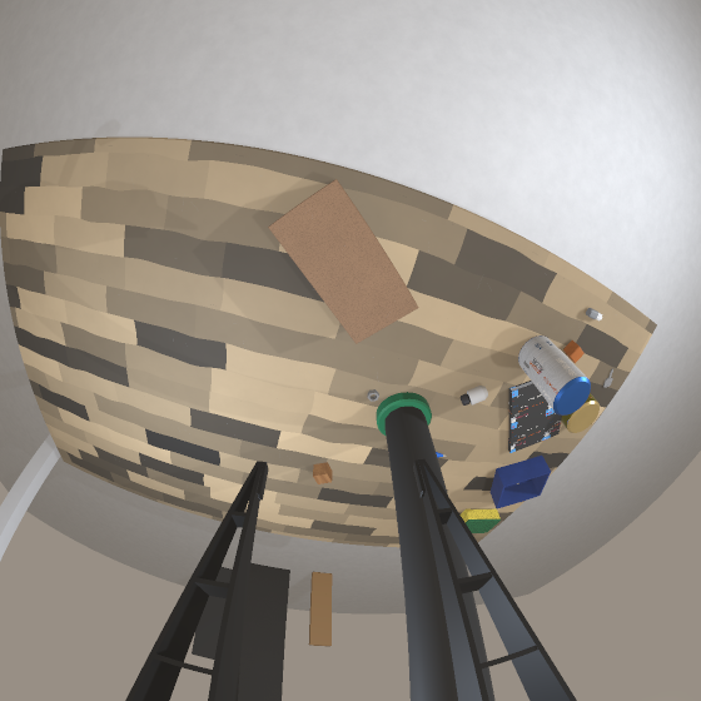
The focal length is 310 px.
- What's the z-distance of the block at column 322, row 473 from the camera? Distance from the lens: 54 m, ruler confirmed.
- 54 m can't be right. It looks like about 54 centimetres.
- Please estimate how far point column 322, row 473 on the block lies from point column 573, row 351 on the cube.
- 49 centimetres.
